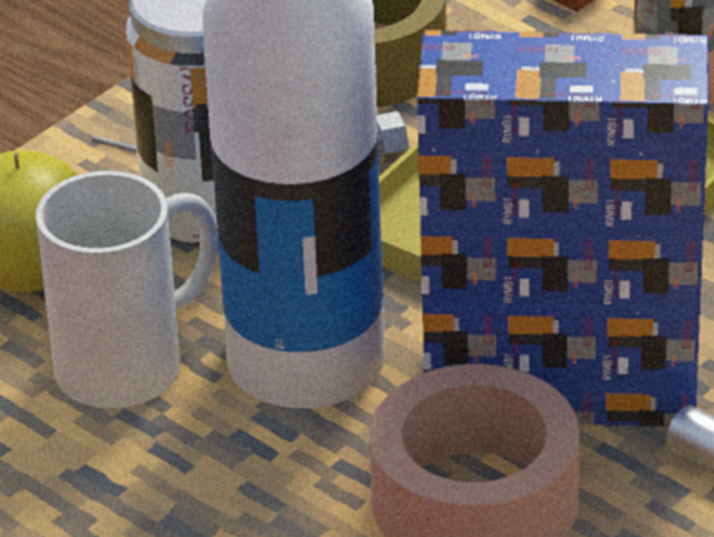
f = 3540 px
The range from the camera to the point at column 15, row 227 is 1.97m.
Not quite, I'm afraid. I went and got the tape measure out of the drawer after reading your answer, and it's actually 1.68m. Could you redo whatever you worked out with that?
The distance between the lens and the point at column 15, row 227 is 1.68m.
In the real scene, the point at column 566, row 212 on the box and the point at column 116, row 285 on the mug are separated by 0.21m, point to point.
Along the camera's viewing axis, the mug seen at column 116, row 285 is 1.61m out.
